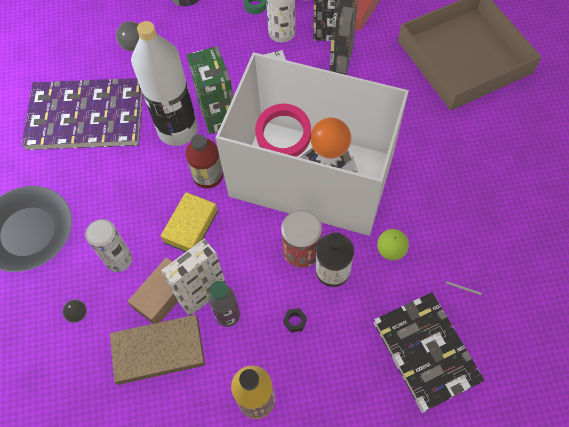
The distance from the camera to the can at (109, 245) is 113.5 cm.
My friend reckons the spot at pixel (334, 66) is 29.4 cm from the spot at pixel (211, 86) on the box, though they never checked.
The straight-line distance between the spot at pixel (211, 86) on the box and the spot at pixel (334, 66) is 31.9 cm.
